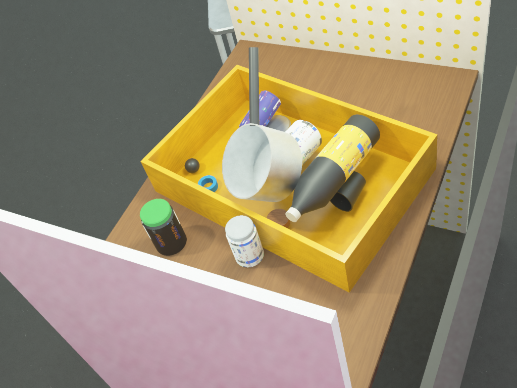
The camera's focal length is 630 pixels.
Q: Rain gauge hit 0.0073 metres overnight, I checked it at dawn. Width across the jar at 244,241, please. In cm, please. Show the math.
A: Depth ≈ 139.7 cm
Endpoints: (230, 246), (258, 236)
Size in the image = √((258 - 230)² + (246 - 236)²) = 30 px
True size = depth · size in the image / focal length = 139.7 · 30 / 630 = 6.7 cm
